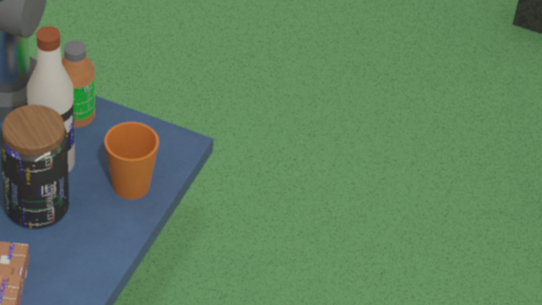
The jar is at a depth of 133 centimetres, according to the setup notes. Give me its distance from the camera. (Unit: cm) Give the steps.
Distance from the camera = 133.0 cm (your figure)
There's nothing to calculate: the depth is 133.0 cm.
